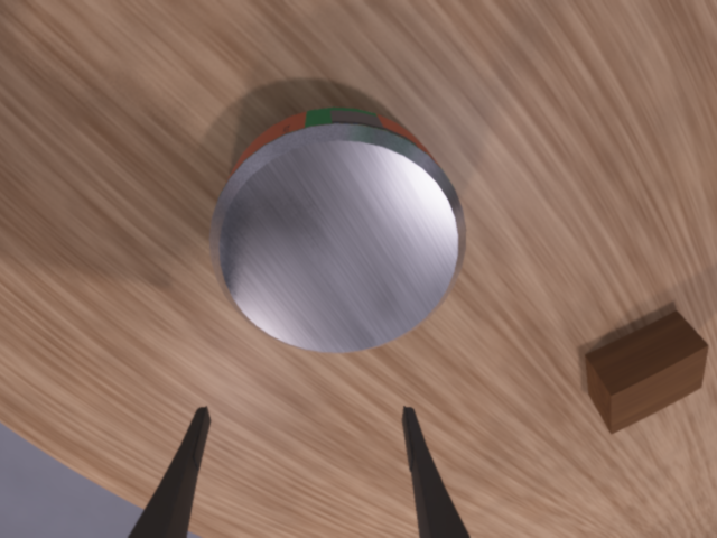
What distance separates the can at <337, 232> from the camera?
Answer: About 14.4 cm.
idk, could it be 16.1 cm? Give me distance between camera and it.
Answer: About 14.4 cm.
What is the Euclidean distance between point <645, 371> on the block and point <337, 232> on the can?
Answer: About 17.3 cm.
